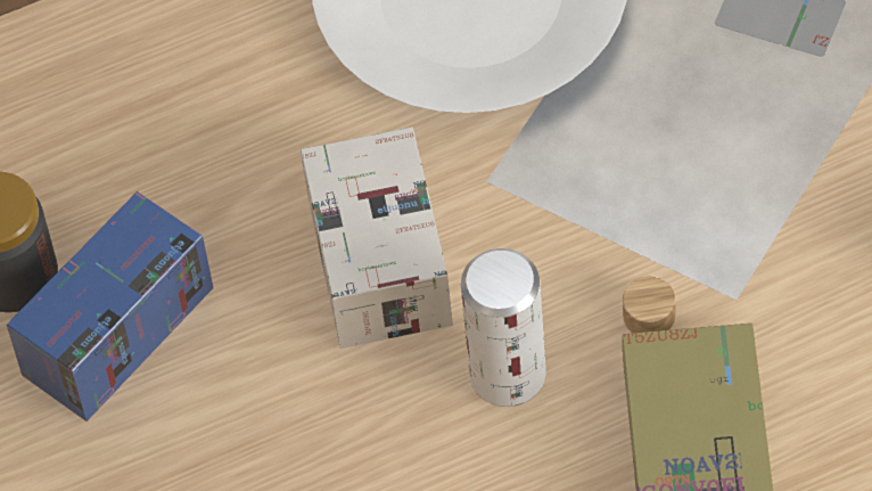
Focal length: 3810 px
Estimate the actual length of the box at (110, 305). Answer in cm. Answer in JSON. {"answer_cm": 15}
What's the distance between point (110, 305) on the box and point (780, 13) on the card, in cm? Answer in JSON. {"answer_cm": 55}
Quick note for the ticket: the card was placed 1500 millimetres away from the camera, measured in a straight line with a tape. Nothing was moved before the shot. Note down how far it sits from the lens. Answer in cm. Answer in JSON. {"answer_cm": 150}
